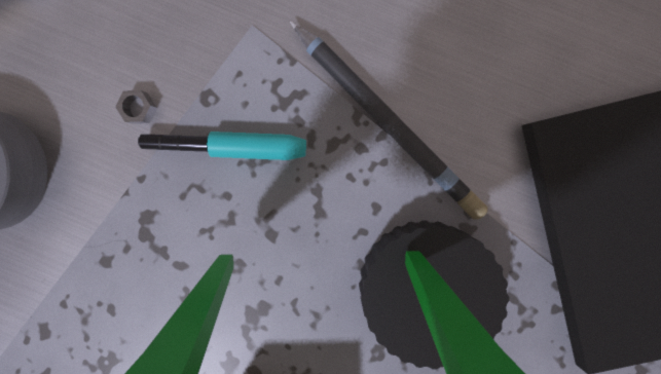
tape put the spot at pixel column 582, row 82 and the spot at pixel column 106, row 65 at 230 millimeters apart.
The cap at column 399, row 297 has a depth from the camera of 180 millimeters.
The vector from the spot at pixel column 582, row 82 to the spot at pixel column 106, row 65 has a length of 230 millimeters.
